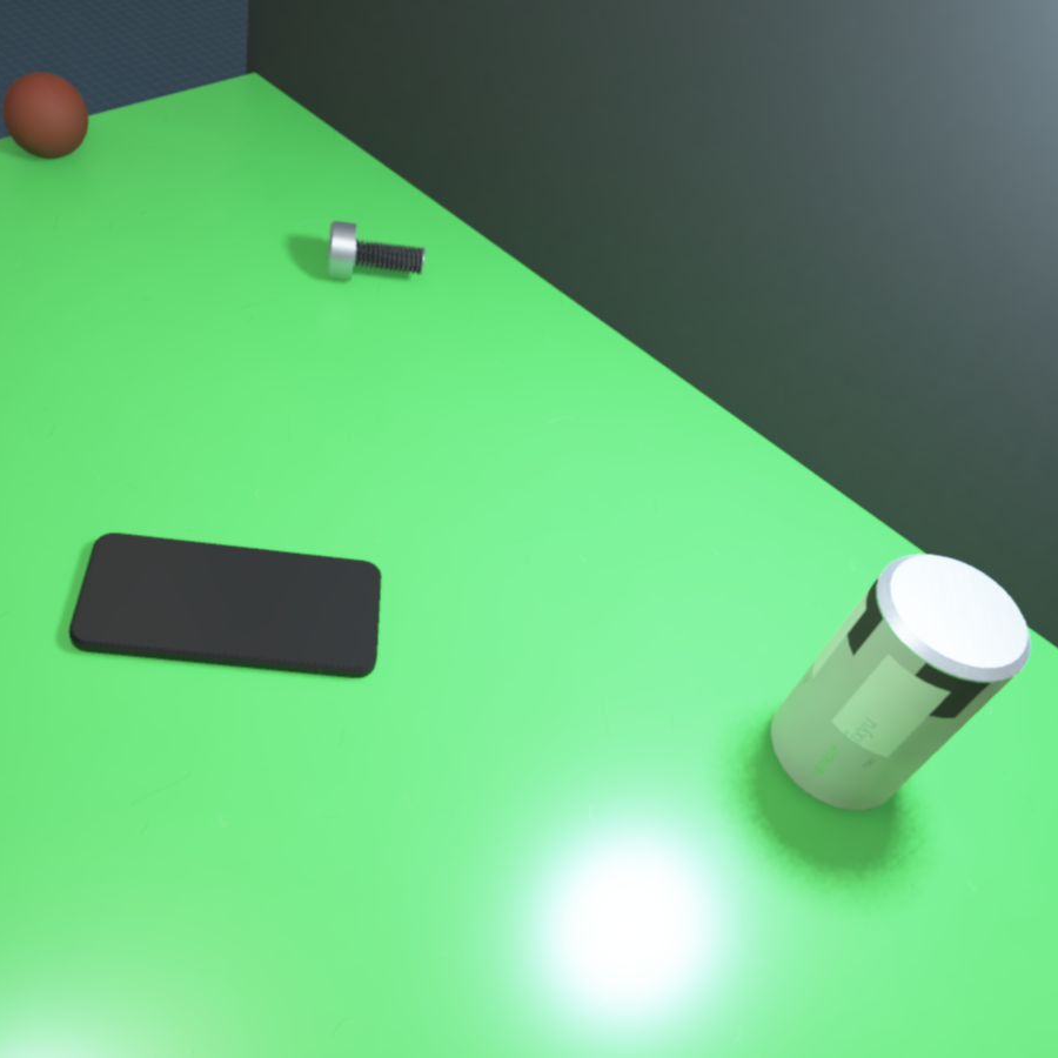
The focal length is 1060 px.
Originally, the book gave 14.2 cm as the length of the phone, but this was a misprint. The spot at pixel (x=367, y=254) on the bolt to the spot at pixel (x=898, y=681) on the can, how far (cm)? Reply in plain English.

I get 43.5 centimetres.

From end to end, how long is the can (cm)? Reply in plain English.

13.2 centimetres.

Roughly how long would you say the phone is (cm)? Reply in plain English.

14.5 centimetres or so.

